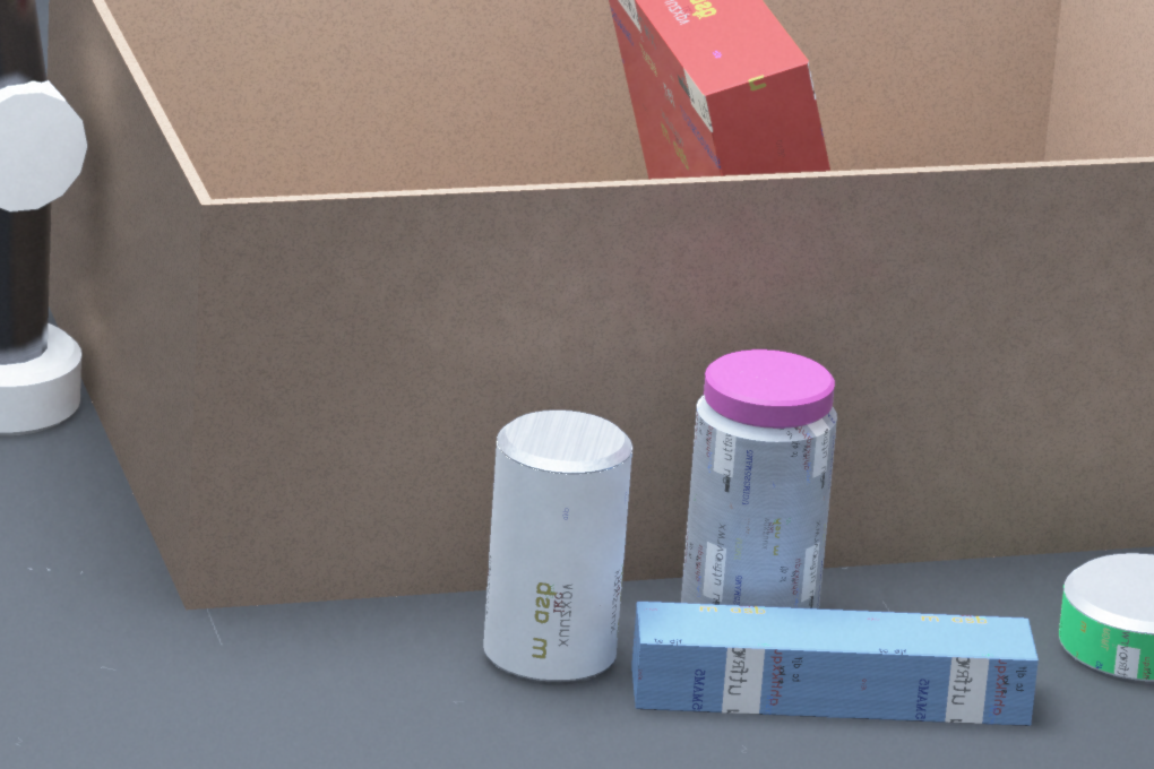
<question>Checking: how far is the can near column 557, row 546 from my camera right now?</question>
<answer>about 264 centimetres</answer>
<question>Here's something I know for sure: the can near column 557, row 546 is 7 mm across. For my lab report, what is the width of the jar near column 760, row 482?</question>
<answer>about 7 centimetres</answer>
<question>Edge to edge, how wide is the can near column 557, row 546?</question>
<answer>It looks closer to 7 centimetres, so I'd double-check that 7 mm.</answer>
